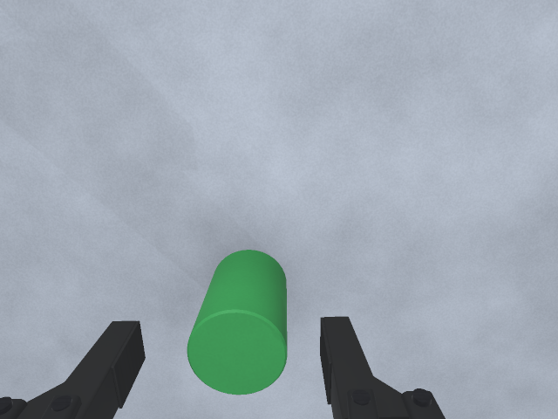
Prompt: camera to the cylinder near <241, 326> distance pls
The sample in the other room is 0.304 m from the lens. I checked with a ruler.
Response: Approx. 0.122 m

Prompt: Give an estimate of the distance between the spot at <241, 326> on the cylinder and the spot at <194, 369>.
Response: Approx. 0.023 m

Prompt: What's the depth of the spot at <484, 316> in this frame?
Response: Approx. 0.175 m

